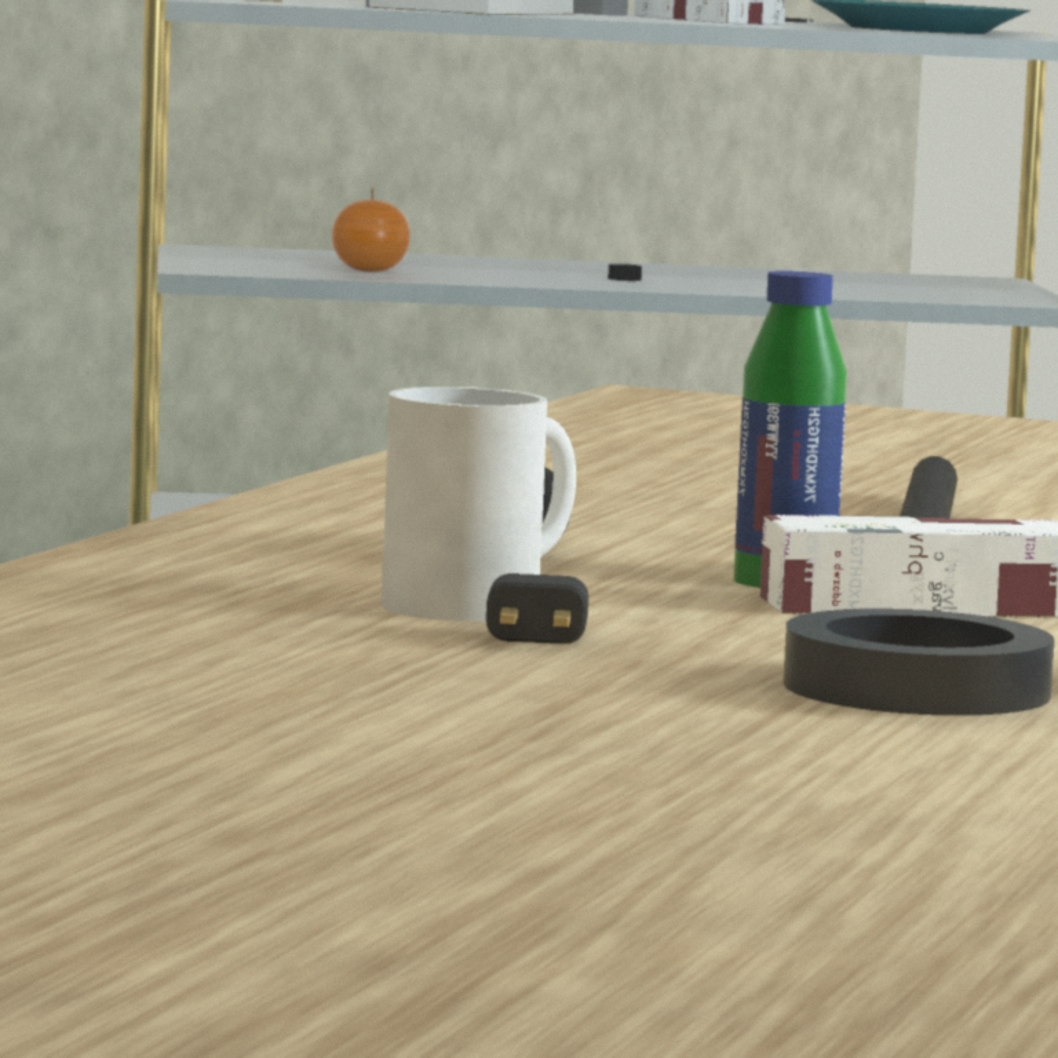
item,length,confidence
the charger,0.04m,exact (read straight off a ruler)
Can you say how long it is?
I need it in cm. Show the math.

Actual size = 4.0 cm (your figure)
There's nothing to calculate: the length is 4.0 cm.
